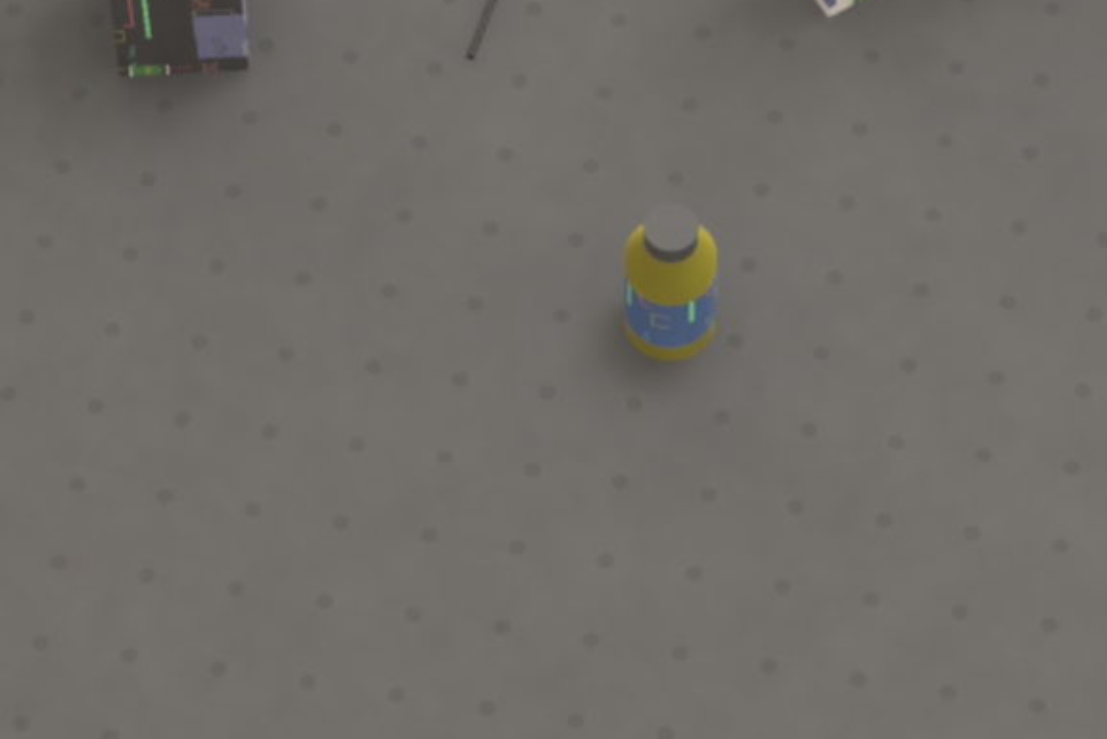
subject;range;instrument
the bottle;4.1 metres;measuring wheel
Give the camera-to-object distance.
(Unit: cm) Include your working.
Distance from the camera = 410.0 cm (given)
Answer: 410.0 cm
